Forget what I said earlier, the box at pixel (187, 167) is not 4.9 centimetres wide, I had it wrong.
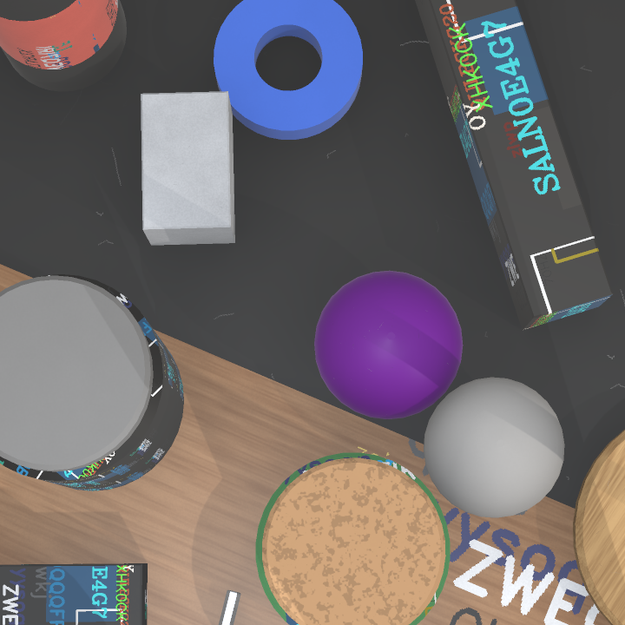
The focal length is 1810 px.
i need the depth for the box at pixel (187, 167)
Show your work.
Actual size: about 4.1 cm
Edge pixels: (141, 169), (233, 167)
Size in pixels = sqrt((233 - 141)^2 + (169 - 167)^2) = 92 px
Distance from the camera = focal length * actual size / size in pixels = 1810 * 4.1 / 92 = 80.7 cm
